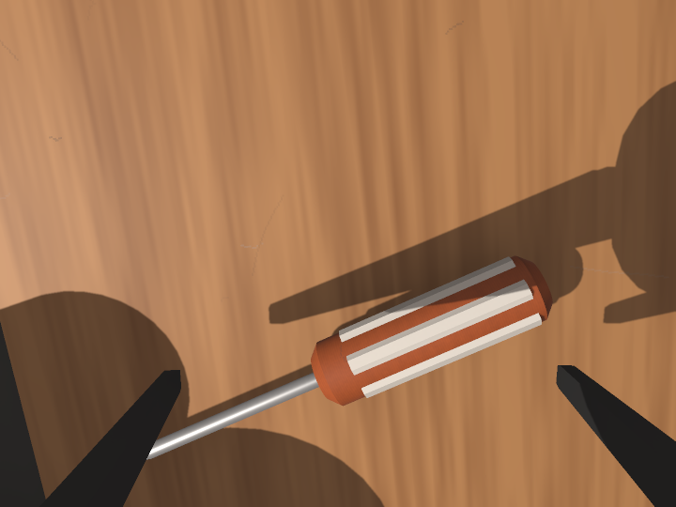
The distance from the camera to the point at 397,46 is 14 cm.
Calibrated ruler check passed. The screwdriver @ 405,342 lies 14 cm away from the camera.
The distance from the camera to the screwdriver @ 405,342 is 14 cm.
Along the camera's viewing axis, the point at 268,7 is 13.9 cm out.
